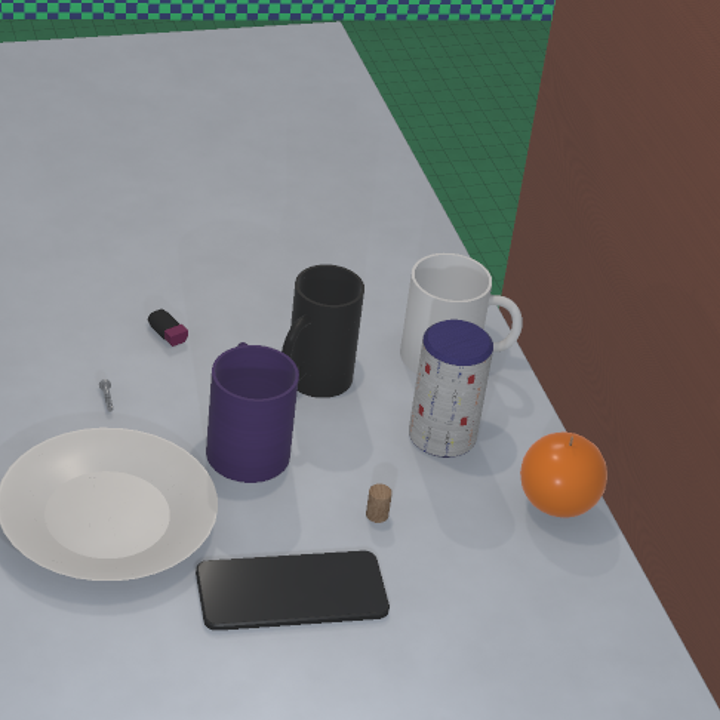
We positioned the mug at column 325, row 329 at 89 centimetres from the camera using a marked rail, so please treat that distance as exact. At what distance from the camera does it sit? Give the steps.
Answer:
Depth ~ 89.0 cm, as given
No estimate is needed, so the answer is 89.0 cm.
